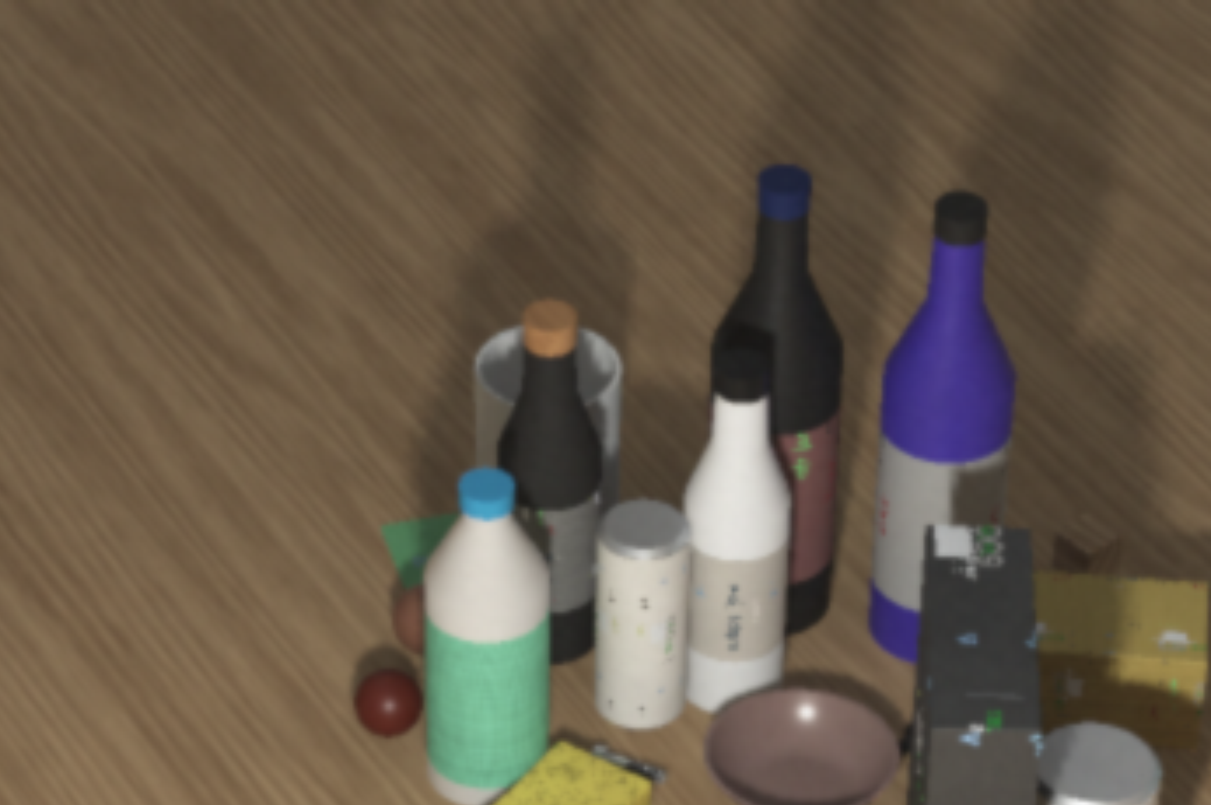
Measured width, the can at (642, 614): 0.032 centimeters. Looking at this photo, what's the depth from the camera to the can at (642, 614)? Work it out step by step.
0.032 centimeters can't be right, so I'll go by the picture.
True size: about 5.2 cm
Opposite edges: (596, 616), (687, 616)
Apparent size = 687 - 596 = 91 px
Focal length: about 5160 px
Depth = focal length * true size / apparent size = 5160 * 5.2 / 91 = 294.9 cm
